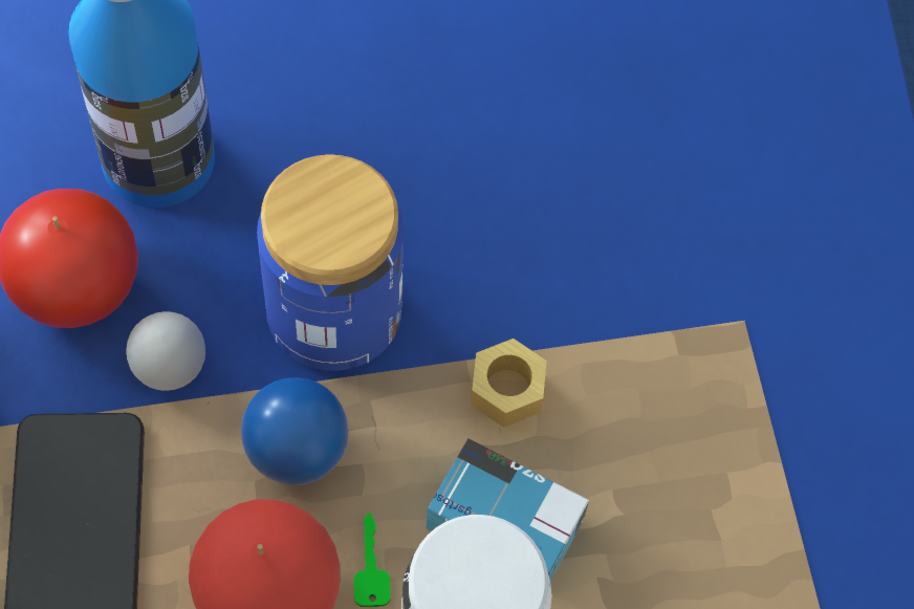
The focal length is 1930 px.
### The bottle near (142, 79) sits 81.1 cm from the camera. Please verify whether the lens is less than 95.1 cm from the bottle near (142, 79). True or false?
True

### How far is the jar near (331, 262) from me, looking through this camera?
78.9 cm

